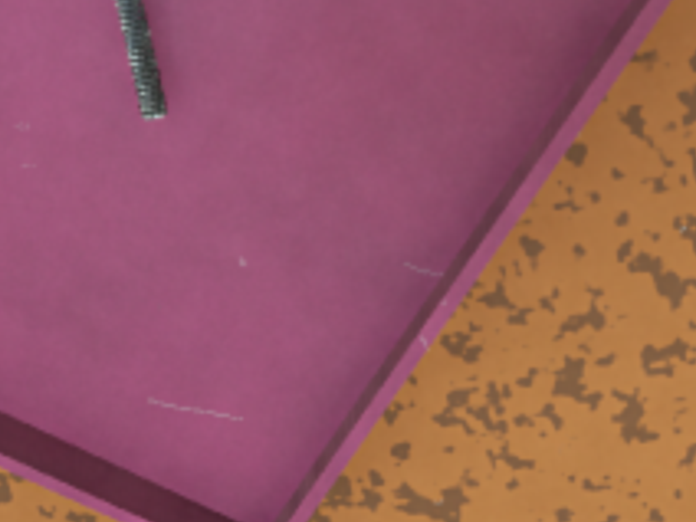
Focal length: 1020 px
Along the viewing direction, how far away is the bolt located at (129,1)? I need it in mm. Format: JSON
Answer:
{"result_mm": 183}
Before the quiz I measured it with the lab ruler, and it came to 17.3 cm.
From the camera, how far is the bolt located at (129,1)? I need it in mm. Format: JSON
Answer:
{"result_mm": 173}
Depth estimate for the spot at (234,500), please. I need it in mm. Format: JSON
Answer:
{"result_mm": 228}
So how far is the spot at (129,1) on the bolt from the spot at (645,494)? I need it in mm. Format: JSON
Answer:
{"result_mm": 144}
